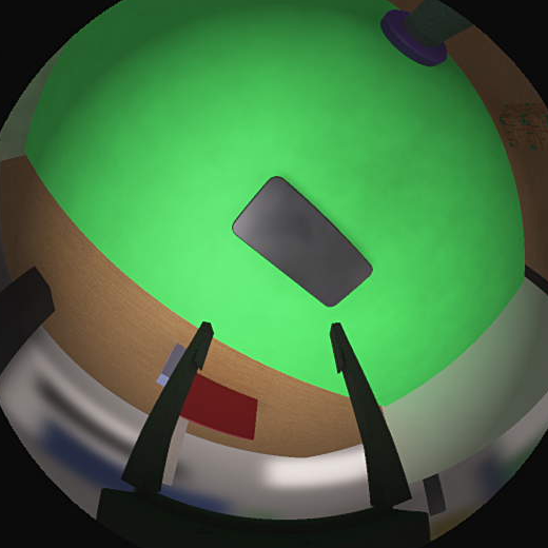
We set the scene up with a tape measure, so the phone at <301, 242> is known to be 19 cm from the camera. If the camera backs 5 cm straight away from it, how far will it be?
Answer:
24 cm
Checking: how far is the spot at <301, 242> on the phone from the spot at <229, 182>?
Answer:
approx. 9.4 cm
